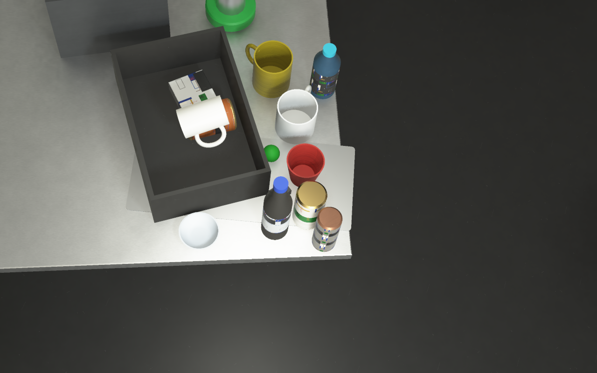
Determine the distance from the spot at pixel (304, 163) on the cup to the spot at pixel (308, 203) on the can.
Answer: around 19 cm
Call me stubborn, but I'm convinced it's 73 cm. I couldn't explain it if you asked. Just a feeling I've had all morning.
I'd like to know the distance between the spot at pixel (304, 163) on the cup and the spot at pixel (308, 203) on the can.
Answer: around 19 cm
